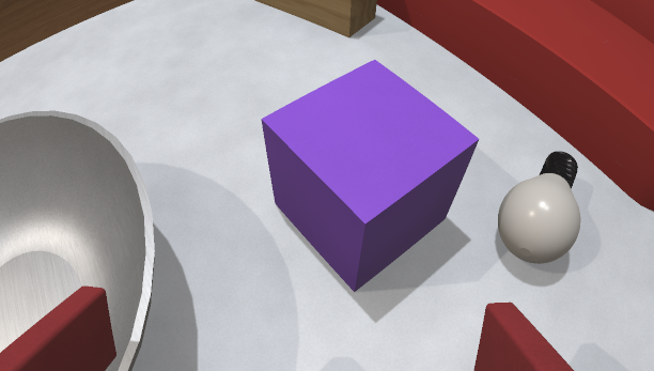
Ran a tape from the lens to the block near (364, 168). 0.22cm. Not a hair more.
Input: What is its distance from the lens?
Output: 0.22cm can't be right. It looks like about 13.7cm.
